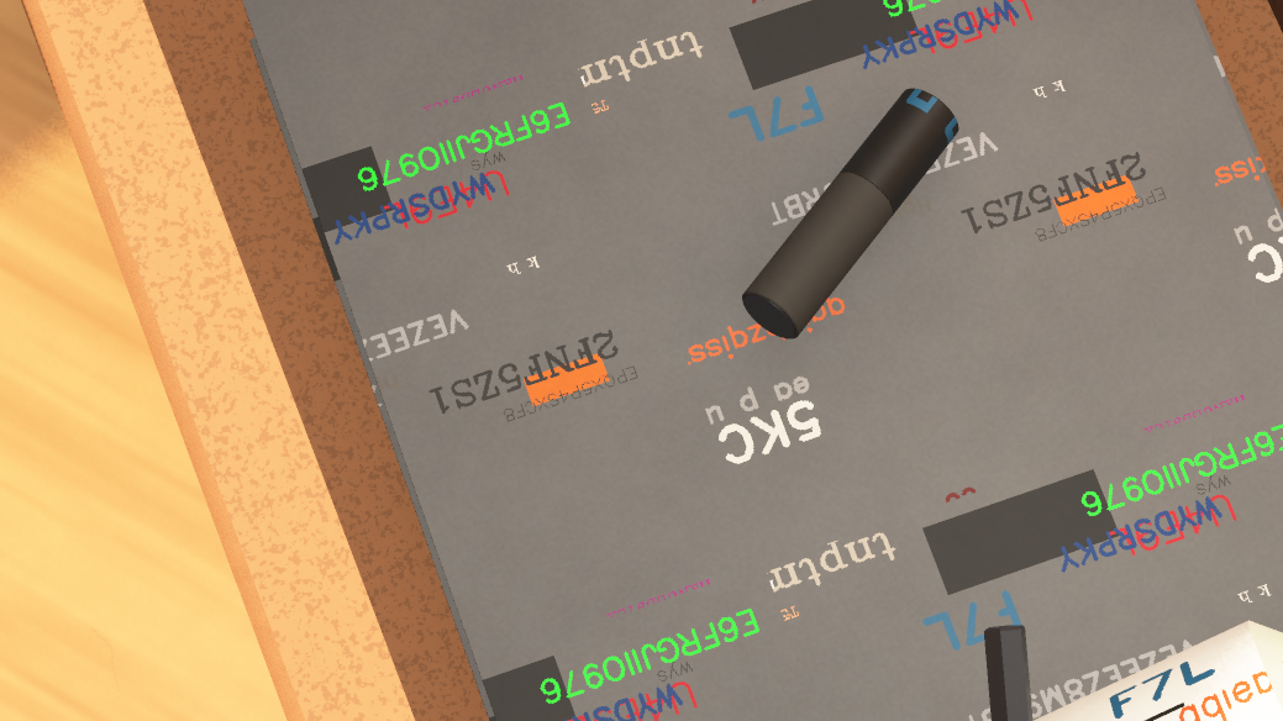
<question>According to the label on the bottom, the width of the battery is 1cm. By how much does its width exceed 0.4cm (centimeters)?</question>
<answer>0.6cm</answer>
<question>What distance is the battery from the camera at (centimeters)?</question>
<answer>74.8cm</answer>
